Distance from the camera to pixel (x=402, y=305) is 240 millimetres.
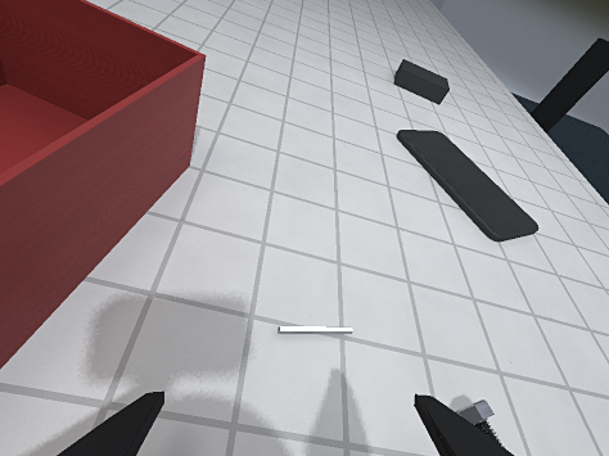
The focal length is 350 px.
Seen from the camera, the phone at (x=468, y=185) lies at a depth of 372 millimetres.
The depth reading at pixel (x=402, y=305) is 240 millimetres.
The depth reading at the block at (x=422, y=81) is 521 millimetres.
